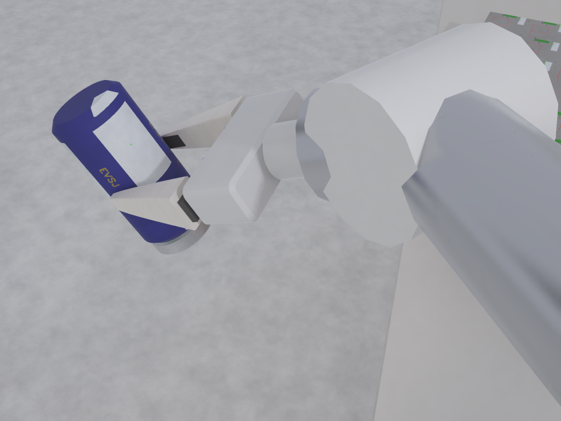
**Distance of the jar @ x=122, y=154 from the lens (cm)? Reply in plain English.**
That's 52.4 centimeters.

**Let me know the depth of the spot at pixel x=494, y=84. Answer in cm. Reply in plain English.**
That's 36.3 centimeters.

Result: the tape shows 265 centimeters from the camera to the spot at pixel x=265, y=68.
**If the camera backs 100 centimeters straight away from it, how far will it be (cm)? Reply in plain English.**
Going by the figure you gave, it's 365 centimeters.

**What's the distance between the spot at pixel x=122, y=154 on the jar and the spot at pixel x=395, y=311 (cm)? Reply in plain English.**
Straight line: 27.5 centimeters.

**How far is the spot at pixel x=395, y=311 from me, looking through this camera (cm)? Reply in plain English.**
60.4 centimeters from the camera.

